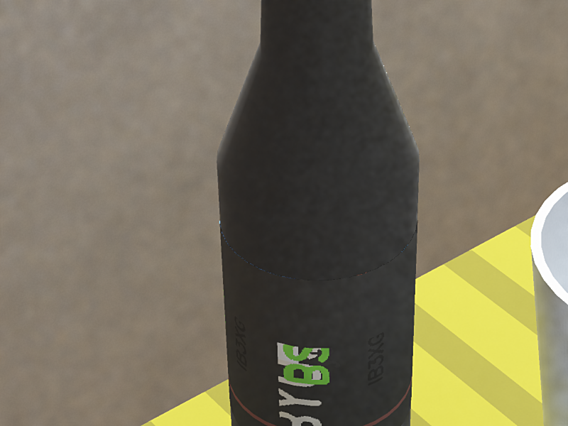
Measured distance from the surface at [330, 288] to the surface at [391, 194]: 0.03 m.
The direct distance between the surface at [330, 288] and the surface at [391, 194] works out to 0.03 m.
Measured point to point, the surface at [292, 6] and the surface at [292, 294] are 0.08 m apart.
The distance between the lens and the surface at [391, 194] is 0.44 m.
